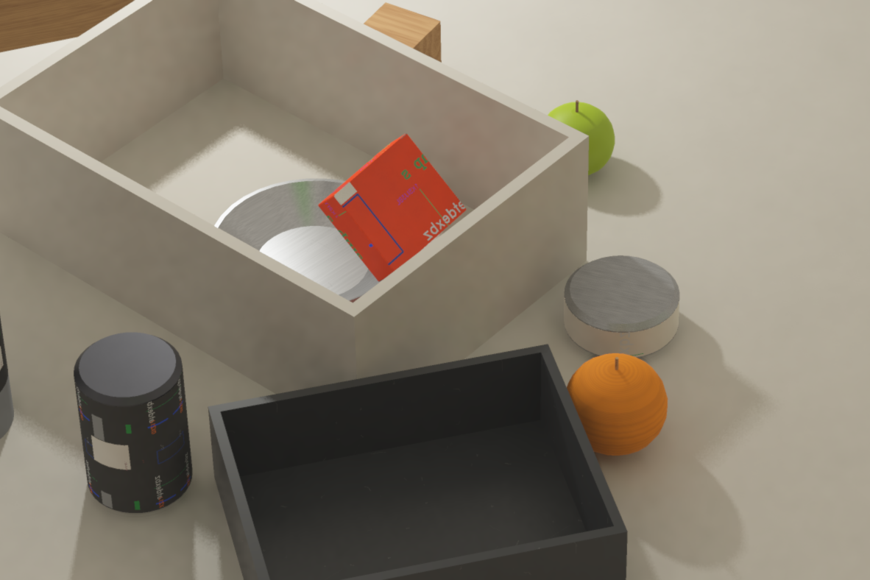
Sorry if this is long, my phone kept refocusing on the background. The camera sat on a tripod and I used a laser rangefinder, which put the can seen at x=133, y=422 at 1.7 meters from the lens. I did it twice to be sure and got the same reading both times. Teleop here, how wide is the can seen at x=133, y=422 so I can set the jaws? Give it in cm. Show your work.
Distance from the camera = 170.0 cm (from the question)
Edge pixels: (80, 429), (187, 416)
Span in pixels = sqrt((187 - 80)**2 + (429 - 416)**2) = 108 px
Focal length ~ 3100 px
Real span = distance from the camera * span in pixels / focal length = 170.0 * 108 / 3100 = 5.9 cm
